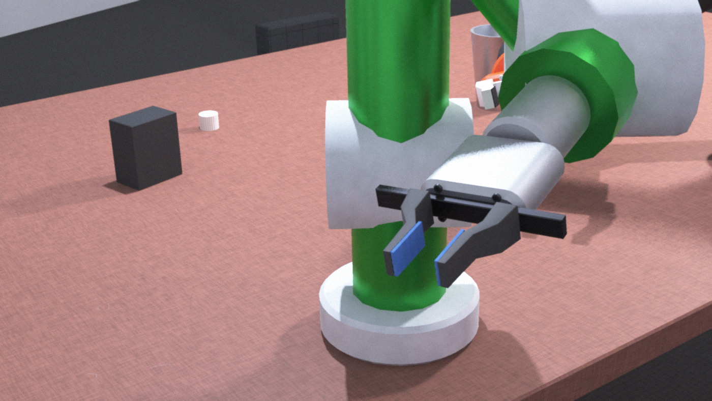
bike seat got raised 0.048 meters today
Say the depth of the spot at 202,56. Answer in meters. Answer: 4.04 meters.
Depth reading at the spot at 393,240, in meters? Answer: 0.482 meters.
